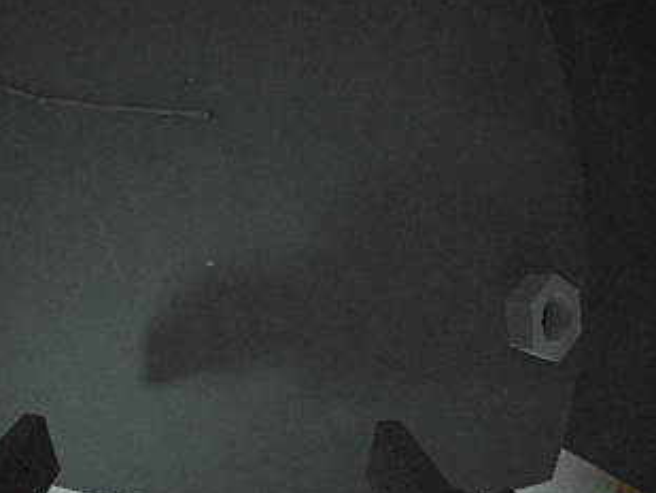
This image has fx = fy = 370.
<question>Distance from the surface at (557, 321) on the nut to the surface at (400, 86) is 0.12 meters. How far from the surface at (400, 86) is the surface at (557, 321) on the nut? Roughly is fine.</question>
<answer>No need to estimate: it's 0.12 meters.</answer>
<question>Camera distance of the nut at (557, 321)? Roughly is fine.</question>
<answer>0.14 meters from the camera.</answer>
